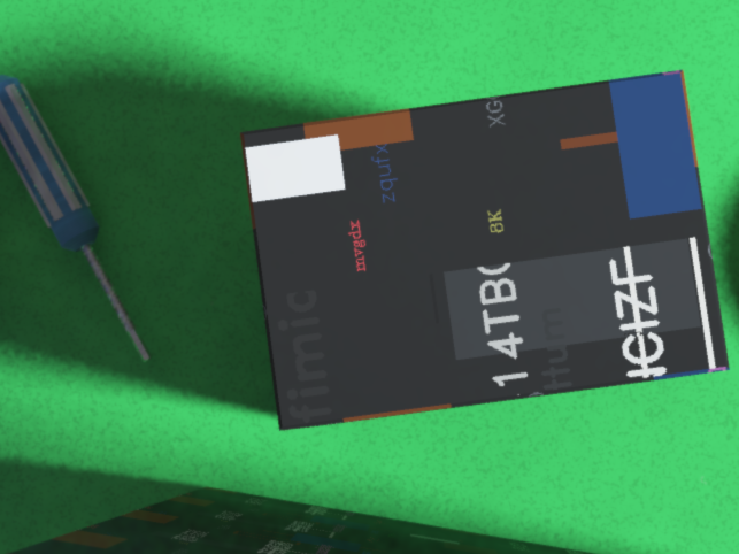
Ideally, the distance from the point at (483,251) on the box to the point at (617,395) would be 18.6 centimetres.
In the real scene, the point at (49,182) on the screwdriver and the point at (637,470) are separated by 19.3 centimetres, point to point.
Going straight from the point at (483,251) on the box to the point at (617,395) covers 17.2 centimetres.
